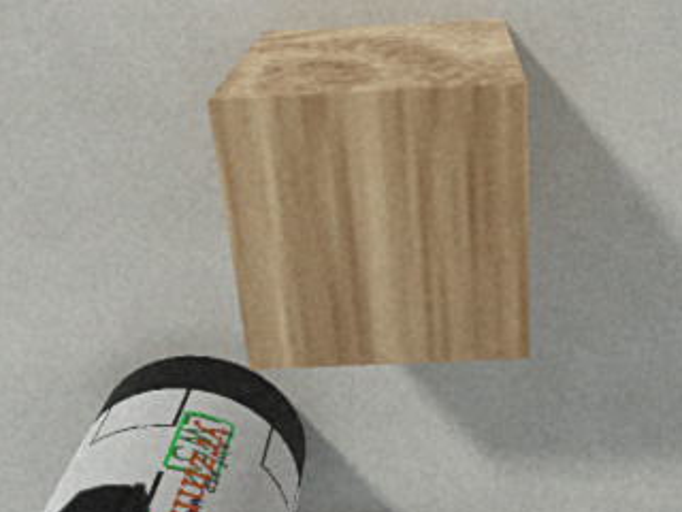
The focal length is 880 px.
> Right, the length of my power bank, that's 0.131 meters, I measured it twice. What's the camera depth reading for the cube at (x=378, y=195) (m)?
about 0.153 meters
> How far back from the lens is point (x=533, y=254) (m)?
about 0.213 meters
